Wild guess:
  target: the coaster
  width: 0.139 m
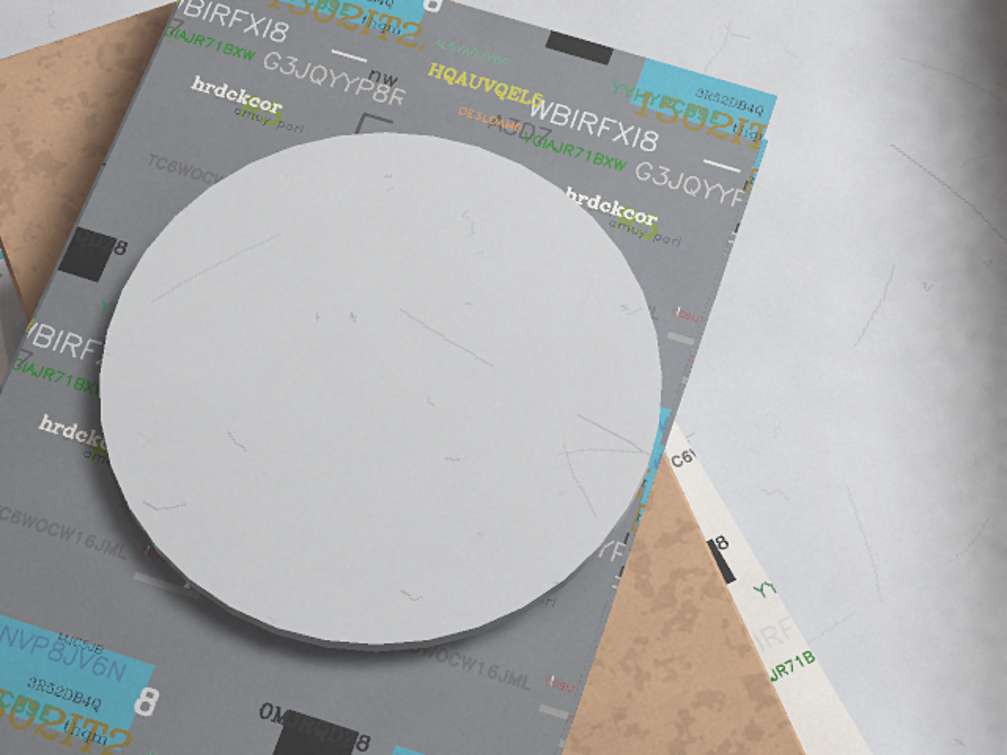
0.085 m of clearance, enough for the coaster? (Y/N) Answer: N
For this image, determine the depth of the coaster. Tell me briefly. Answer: The distance from the camera to the coaster is 0.463 m.
